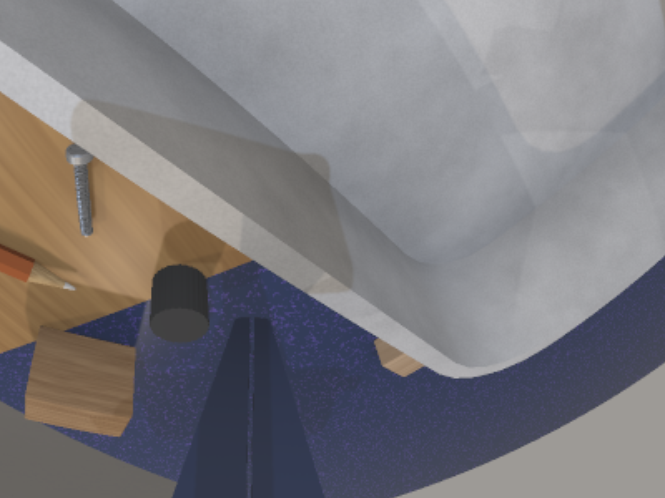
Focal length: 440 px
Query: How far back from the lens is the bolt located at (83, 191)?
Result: ~5.1 inches
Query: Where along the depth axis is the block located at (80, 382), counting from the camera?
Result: ~6.9 inches
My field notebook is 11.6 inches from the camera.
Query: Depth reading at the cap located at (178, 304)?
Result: ~6.3 inches
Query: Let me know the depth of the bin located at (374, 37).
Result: ~4.9 inches
